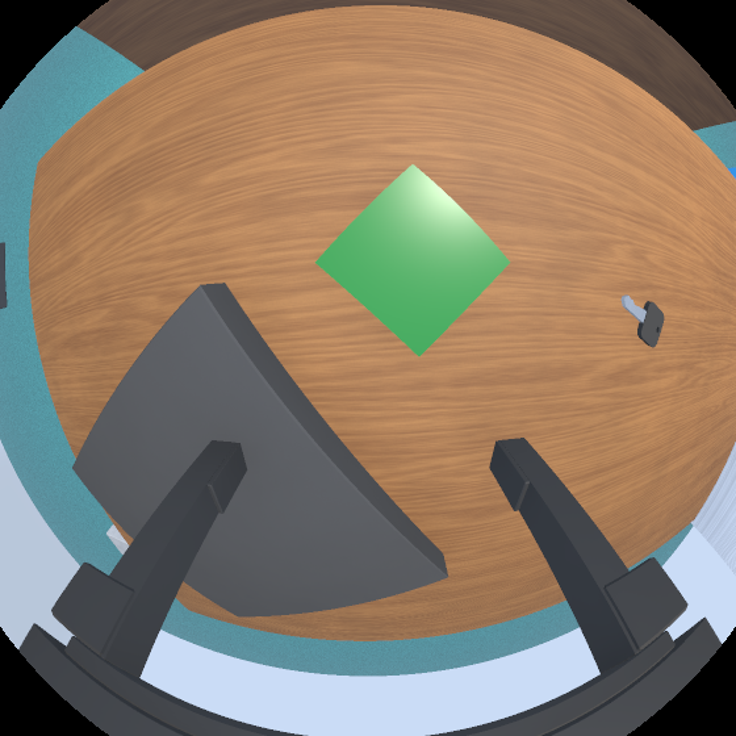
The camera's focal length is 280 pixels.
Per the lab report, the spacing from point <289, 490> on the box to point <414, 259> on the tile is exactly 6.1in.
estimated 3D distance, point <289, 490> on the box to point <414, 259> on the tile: 6.1in
